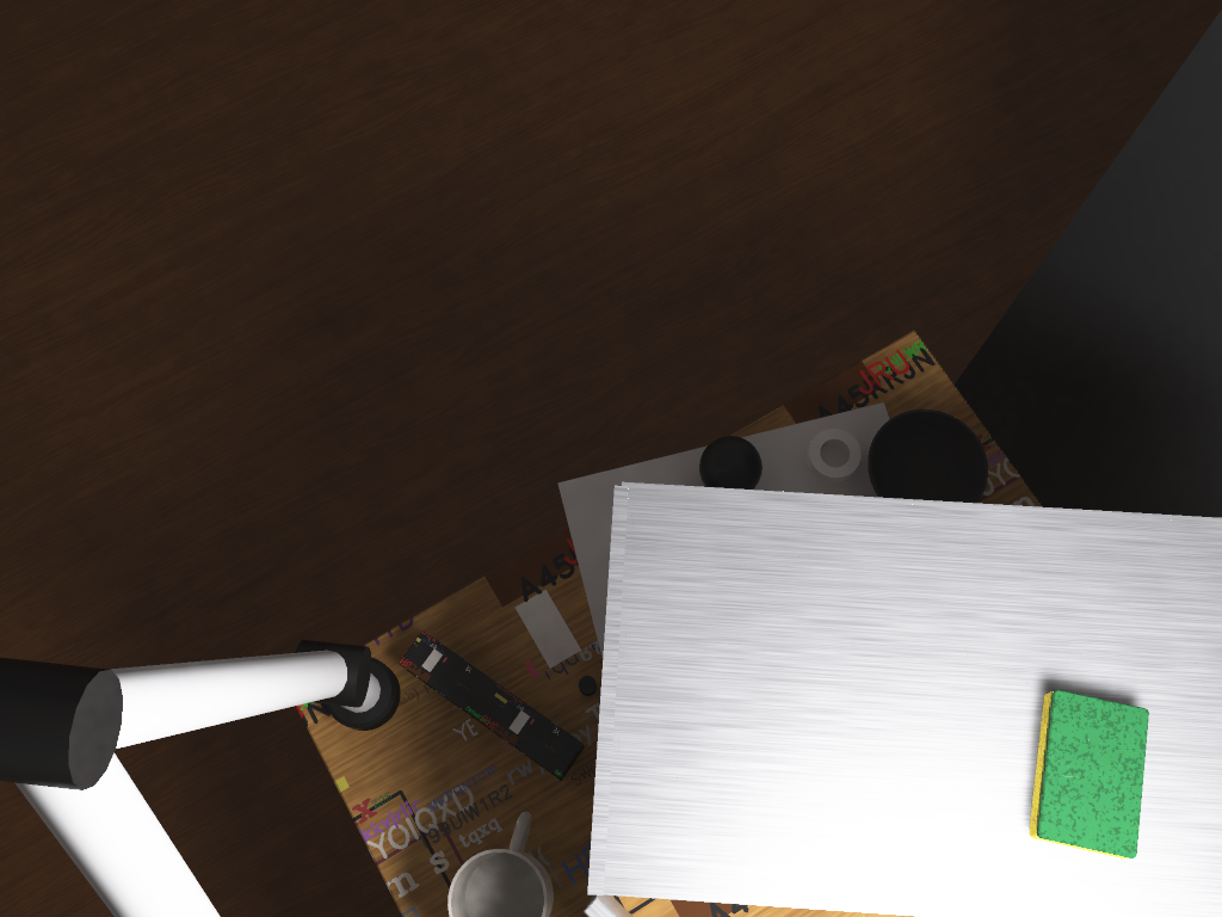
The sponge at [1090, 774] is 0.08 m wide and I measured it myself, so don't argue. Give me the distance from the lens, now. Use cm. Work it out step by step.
Actual size = 8.0 cm (given)
Edge pixels: (1036, 768), (1143, 780)
Size in pixels = √((1143 − 1036)² + (780 − 768)²) = 108 px
Focal length ≈ 1240 px
Depth = focal length × actual size ÷ size in pixels = 1240 × 8.0 ÷ 108 = 91.9 cm
